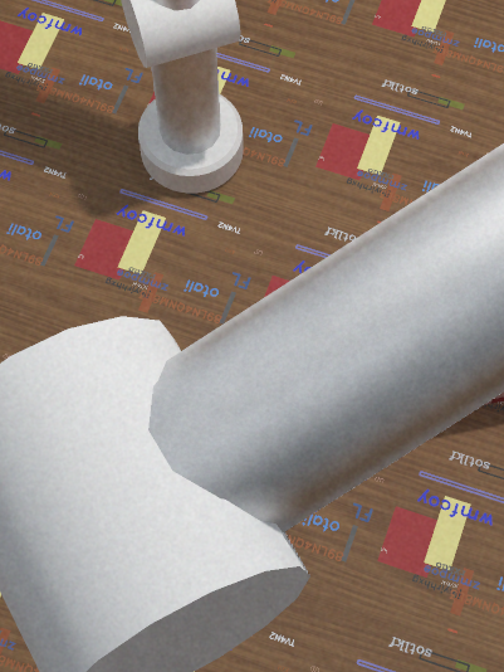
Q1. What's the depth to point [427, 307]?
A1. 21.5 inches

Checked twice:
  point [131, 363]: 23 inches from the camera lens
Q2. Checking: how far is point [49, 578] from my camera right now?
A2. 21.8 inches

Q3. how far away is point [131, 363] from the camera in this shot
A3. 23 inches

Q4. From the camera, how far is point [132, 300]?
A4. 47.1 inches

